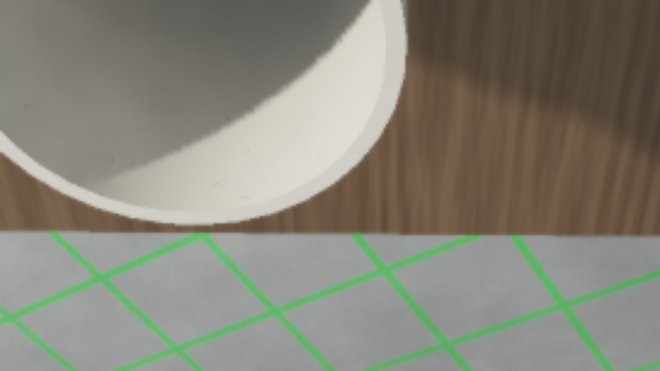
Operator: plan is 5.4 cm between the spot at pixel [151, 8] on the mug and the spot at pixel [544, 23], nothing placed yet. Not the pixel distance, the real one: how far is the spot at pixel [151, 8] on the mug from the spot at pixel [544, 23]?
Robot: About 11.2 cm
